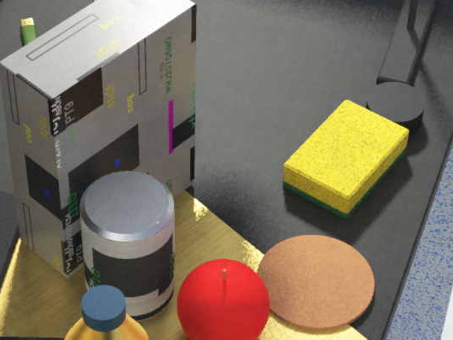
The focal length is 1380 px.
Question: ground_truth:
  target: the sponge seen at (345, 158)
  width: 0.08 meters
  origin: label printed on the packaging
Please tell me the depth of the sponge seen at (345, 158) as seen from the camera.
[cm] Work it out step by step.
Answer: Actual span = 8.0 cm (your figure)
Edge pixels: (316, 131), (376, 185)
Apparent span = √((376 - 316)² + (185 - 131)²) = 81 px
Depth = focal length × actual span / apparent span = 1380 × 8.0 / 81 = 136.3 cm
